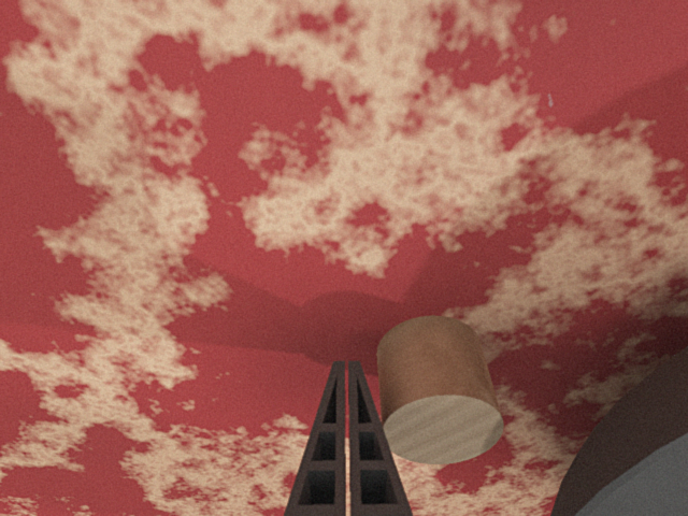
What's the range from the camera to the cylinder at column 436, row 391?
Somewhere near 117 mm.
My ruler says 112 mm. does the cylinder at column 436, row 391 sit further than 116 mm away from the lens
Nope.
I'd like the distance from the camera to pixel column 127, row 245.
That's 118 mm.
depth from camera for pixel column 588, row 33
It's 88 mm away.
